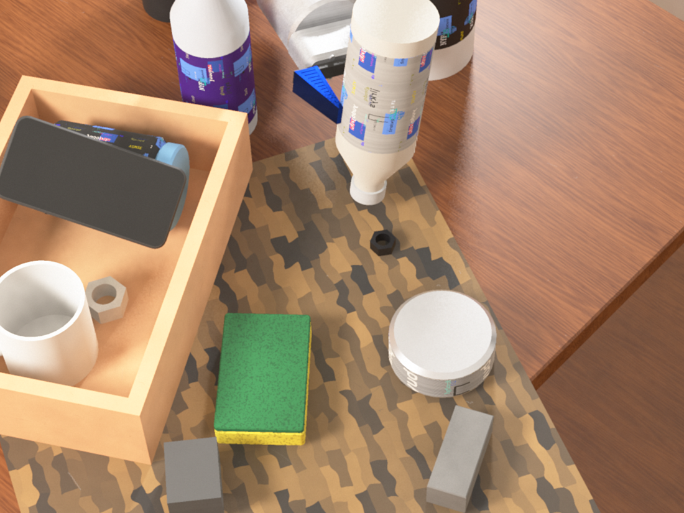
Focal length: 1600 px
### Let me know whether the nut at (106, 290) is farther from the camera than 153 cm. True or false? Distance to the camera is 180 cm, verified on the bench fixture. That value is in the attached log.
True.

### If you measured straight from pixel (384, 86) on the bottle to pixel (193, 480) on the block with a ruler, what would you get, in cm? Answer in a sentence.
Going straight from pixel (384, 86) on the bottle to pixel (193, 480) on the block covers 45 cm.

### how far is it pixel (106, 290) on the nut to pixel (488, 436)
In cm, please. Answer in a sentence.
Between pixel (106, 290) on the nut and pixel (488, 436), the distance is 46 cm.

